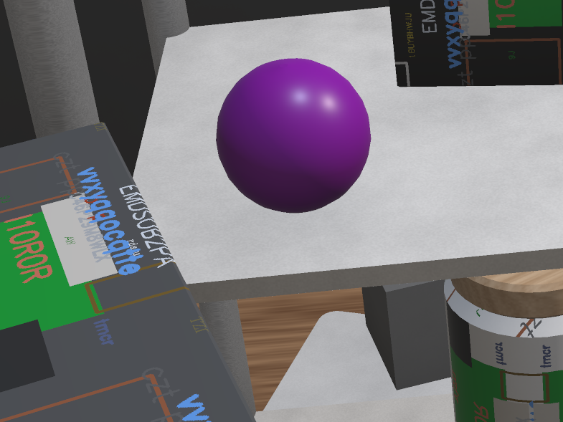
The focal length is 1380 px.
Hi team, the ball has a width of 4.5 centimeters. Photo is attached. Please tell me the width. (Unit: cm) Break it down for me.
True span = 4.5 cm (as stated)
So the width is 4.5 cm.
